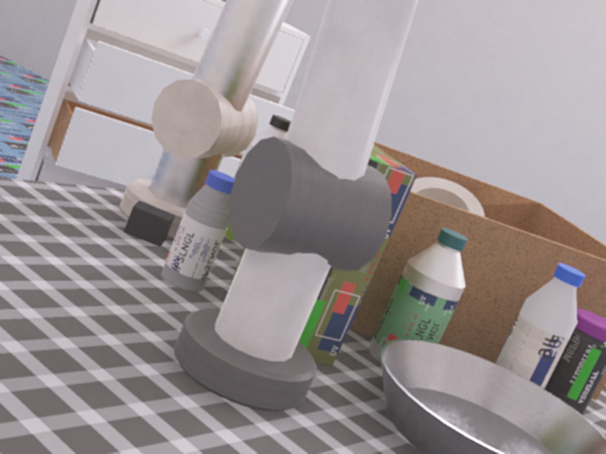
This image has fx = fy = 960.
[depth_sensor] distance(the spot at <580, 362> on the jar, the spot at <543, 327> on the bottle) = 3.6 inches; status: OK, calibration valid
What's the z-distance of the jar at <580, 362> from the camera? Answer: The camera is 41.9 inches from the jar at <580, 362>.
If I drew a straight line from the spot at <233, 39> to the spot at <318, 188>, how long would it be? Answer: It comes to 15.7 inches.
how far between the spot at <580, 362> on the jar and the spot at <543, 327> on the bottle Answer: 3.6 inches
